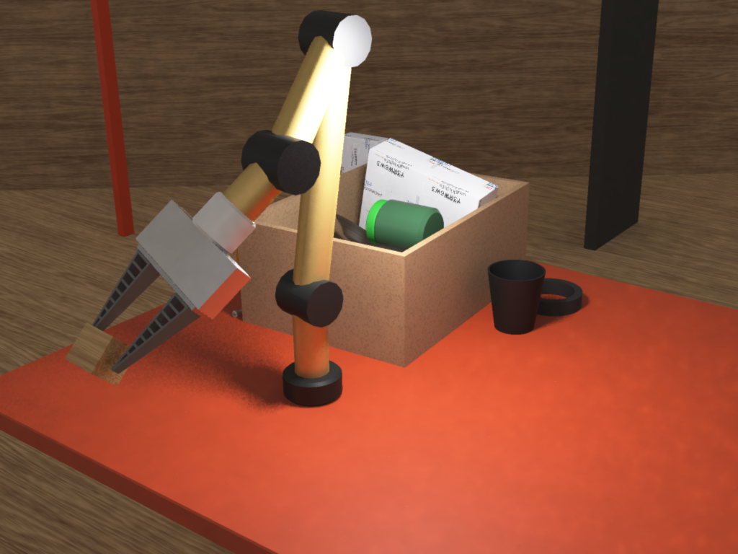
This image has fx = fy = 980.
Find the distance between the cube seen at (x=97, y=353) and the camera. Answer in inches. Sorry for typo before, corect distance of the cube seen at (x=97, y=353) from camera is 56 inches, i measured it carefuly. The cube seen at (x=97, y=353) has a depth from the camera of 56 inches.
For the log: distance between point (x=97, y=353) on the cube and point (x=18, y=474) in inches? Measured point to point, point (x=97, y=353) on the cube and point (x=18, y=474) are 74.2 inches apart.
